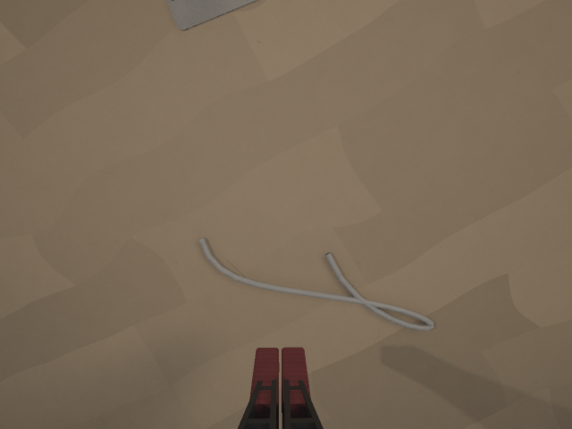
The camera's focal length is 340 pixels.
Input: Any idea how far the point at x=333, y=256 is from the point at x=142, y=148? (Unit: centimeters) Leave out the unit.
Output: 12.9
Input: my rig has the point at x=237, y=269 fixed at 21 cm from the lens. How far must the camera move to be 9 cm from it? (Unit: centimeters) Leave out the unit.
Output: 12
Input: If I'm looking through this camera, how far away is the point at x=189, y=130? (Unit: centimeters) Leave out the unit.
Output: 19.6
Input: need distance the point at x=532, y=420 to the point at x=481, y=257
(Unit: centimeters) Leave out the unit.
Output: 12.1
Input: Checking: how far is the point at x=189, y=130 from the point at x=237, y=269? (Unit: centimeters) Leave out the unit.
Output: 8.8
